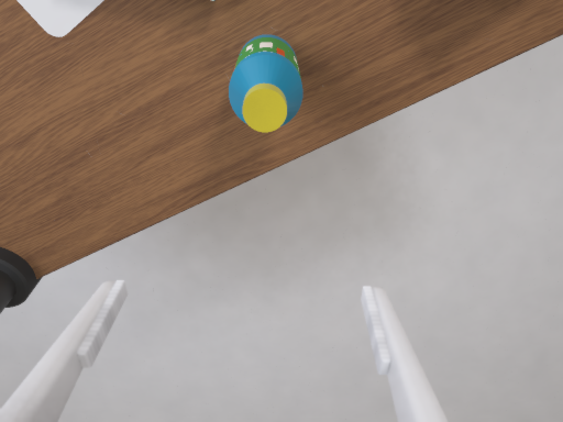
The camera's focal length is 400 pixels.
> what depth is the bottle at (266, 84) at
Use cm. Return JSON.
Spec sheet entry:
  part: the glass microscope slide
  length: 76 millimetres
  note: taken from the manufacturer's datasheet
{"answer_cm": 26.6}
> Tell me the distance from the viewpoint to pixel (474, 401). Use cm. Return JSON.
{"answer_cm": 184.3}
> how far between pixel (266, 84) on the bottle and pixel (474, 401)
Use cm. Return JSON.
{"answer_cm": 206.3}
